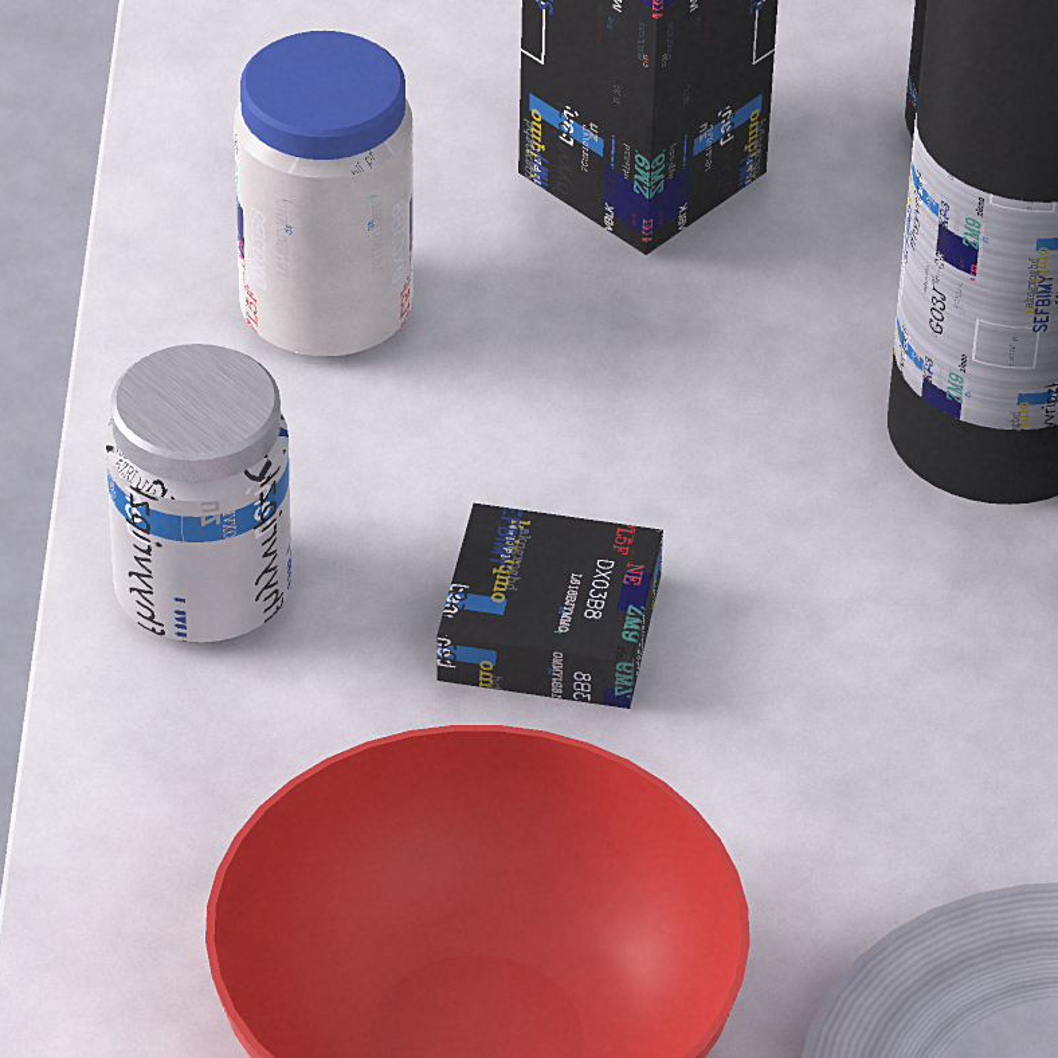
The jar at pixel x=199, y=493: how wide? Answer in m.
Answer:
about 0.07 meters
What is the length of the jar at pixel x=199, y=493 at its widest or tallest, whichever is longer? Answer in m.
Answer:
about 0.11 meters
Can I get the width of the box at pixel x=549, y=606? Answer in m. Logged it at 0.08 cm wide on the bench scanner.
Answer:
It looks closer to 0.08 meters, so I'd double-check that 0.08 cm.
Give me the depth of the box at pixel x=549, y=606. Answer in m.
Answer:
about 1.84 meters
